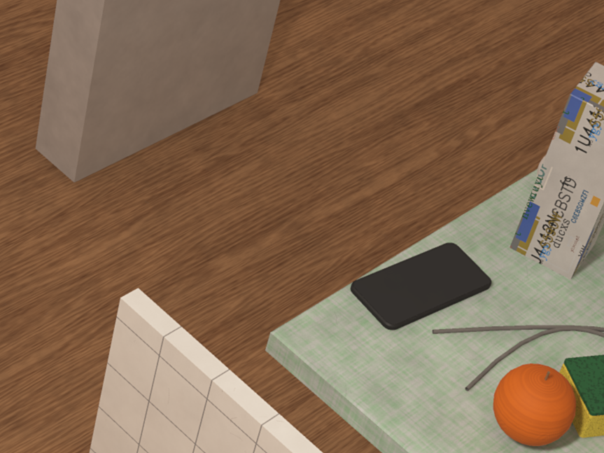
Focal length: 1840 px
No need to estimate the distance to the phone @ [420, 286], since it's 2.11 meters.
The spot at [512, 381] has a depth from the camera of 1.94 meters.
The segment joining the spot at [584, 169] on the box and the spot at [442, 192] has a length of 1.75 meters.
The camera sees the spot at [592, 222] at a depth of 2.12 meters.
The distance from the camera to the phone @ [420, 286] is 2.11 meters.
